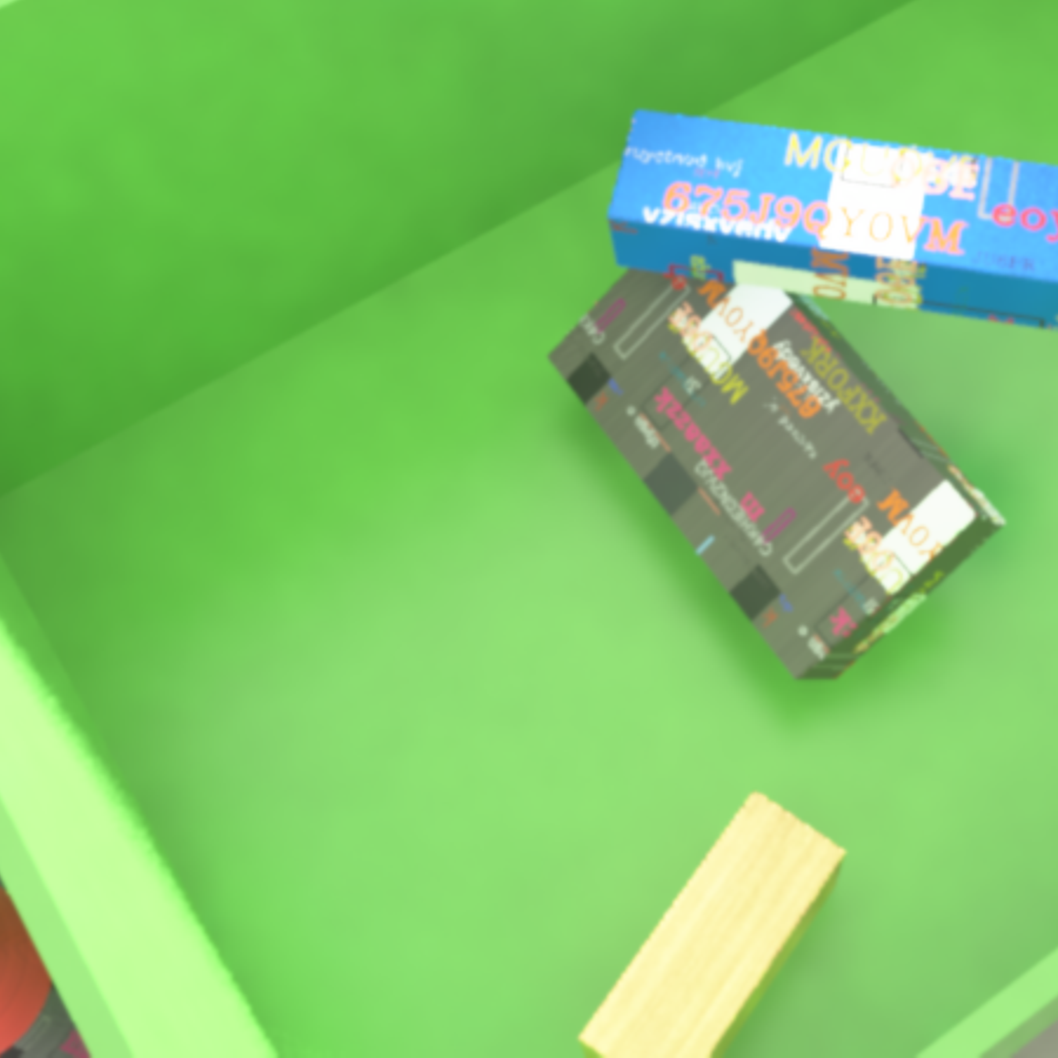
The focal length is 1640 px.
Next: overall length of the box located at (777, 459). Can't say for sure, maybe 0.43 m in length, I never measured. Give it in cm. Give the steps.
Depth ≈ 61.0 cm
Edges: (618, 277), (909, 610)
Size in the image = √((909 − 618)² + (610 − 277)²) = 442 px
Physical size = depth × size in the image / focal length = 61.0 × 442 / 1640 = 16.4 cm
